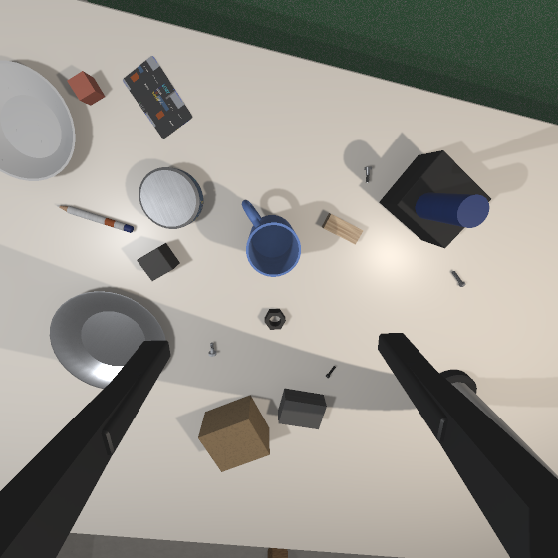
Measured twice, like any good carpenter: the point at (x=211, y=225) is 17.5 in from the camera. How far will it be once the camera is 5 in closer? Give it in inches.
12.5
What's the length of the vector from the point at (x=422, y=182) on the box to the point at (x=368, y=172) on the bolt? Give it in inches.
3.2
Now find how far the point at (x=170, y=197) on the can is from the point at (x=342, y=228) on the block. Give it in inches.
10.2
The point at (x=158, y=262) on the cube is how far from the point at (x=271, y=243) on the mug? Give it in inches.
6.9
